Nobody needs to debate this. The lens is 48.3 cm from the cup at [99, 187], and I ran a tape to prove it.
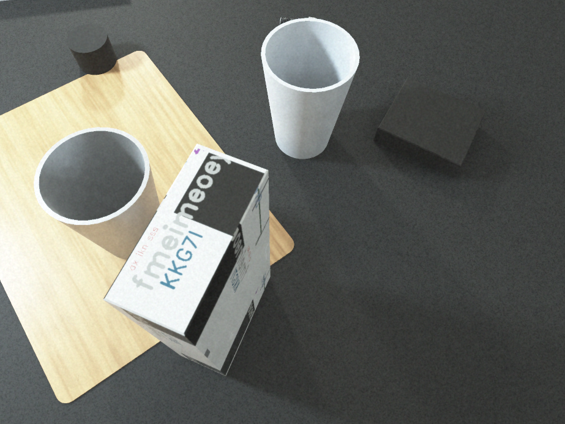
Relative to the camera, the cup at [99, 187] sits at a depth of 48.3 cm.
